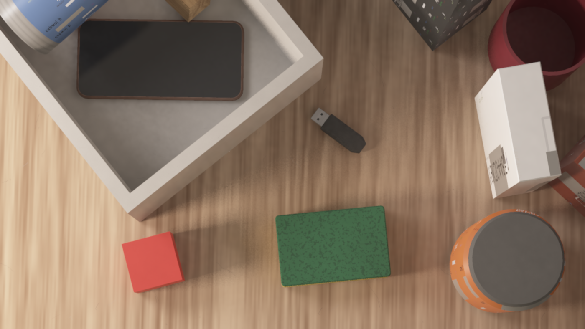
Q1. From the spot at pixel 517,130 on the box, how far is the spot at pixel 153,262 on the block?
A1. Roughly 33 centimetres.

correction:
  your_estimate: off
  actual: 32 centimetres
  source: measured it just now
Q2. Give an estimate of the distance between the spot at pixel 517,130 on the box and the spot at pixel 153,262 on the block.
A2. It comes to 32 centimetres.

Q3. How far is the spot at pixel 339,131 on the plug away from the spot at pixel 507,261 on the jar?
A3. 21 centimetres

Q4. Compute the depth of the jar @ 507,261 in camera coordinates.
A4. That's 136 centimetres.

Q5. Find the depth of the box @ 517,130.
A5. Depth: 134 centimetres.

